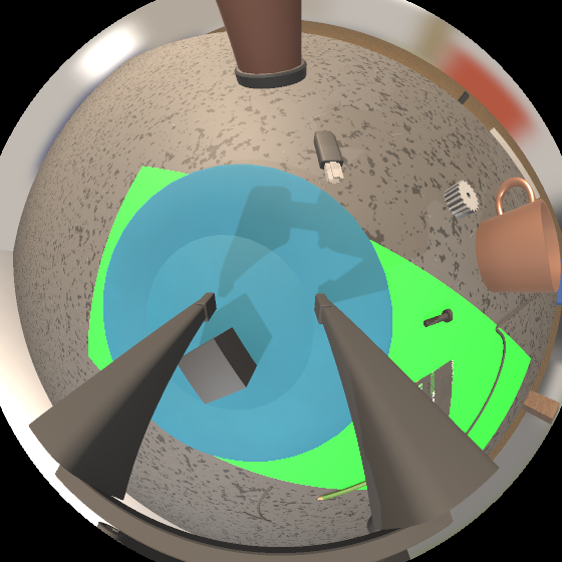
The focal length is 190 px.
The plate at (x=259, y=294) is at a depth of 0.128 m.
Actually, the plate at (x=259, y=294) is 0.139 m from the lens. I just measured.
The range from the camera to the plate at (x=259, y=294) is 0.139 m.
